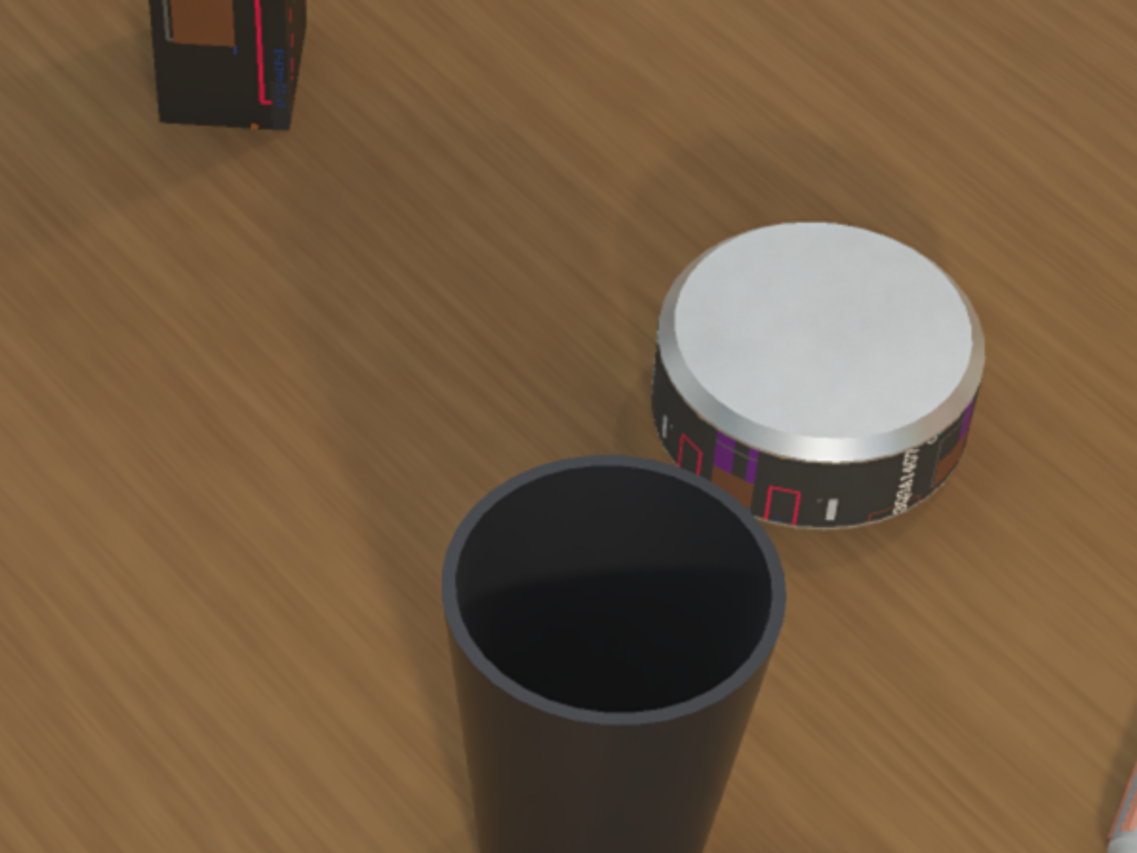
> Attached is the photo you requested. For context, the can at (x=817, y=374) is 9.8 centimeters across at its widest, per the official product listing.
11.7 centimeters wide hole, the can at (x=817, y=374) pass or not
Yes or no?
yes
